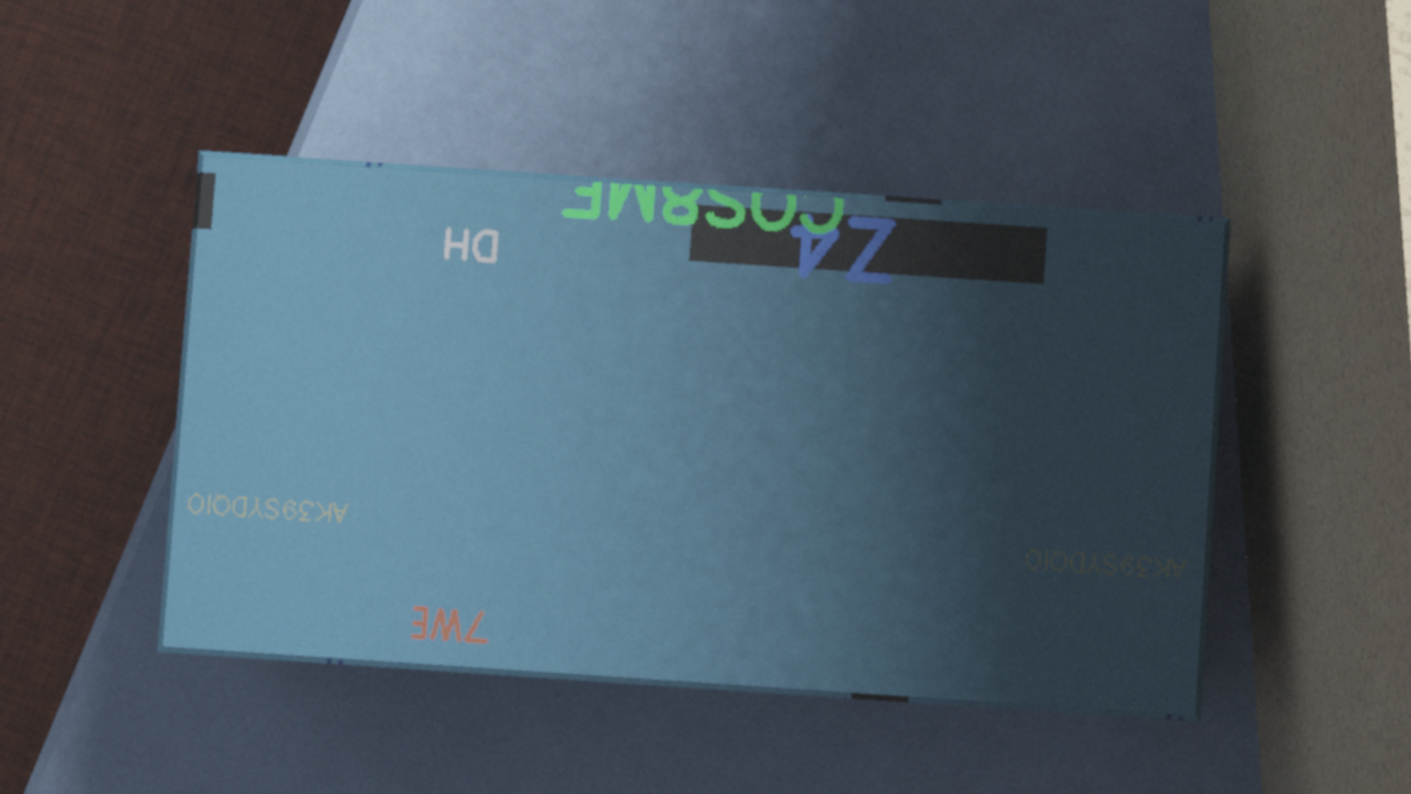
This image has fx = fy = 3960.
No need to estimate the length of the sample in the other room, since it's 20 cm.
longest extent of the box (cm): 13
